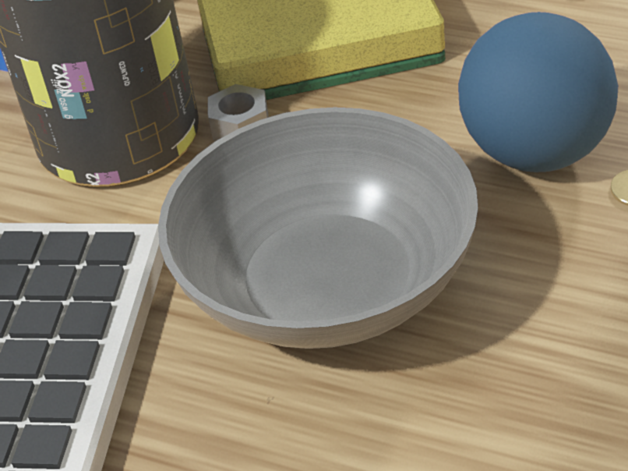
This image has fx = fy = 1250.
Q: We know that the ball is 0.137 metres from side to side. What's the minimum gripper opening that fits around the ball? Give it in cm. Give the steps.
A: Real size = 13.7 cm (your figure)
Answer: 13.7 cm
